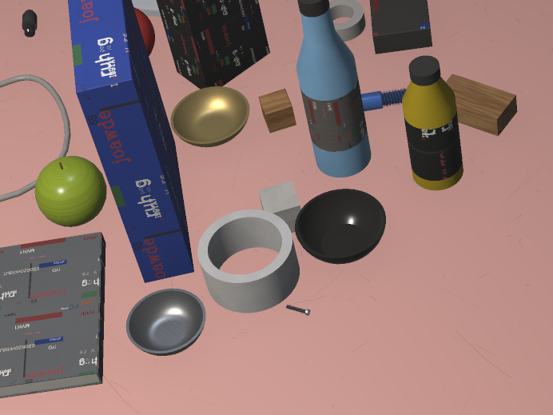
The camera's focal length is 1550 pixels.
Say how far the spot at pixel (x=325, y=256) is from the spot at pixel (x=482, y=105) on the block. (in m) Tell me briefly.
Around 0.26m, point to point.
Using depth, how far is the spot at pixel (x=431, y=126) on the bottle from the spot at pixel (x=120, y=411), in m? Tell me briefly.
It's about 0.42m.
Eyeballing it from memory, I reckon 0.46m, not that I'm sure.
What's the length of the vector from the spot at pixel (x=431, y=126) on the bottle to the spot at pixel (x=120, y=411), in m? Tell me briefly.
That's roughly 0.42m.
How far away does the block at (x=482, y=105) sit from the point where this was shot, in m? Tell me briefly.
Estimated at 1.67m.
